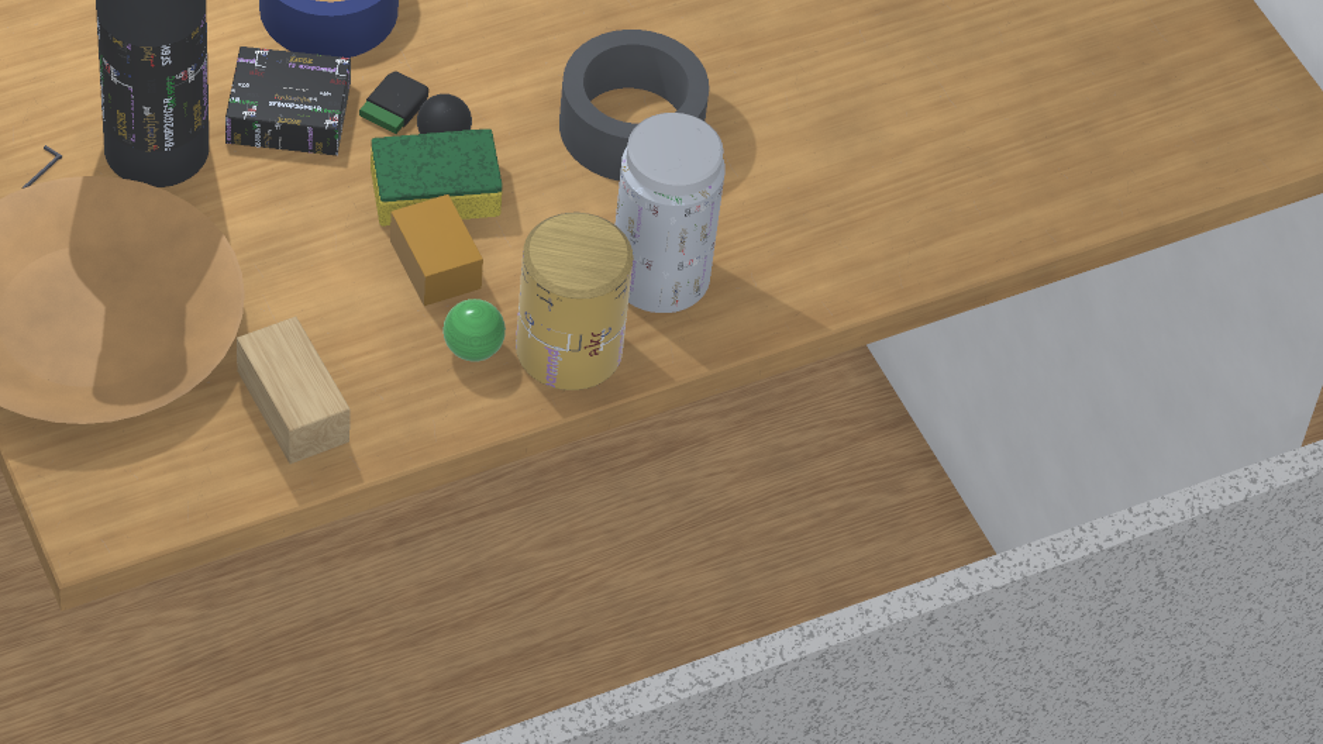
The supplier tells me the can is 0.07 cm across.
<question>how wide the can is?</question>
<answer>It looks closer to 0.07 m, so I'd double-check that 0.07 cm.</answer>
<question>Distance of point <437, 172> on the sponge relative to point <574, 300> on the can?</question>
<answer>roughly 0.2 m</answer>
